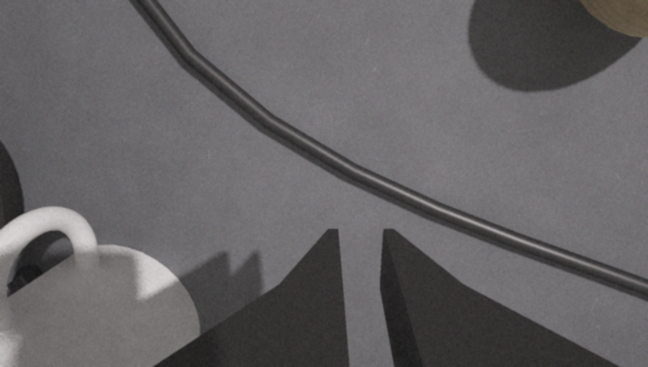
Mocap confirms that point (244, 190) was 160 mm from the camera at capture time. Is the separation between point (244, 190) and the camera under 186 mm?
Yes.
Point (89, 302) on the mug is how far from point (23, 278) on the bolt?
It comes to 55 mm.
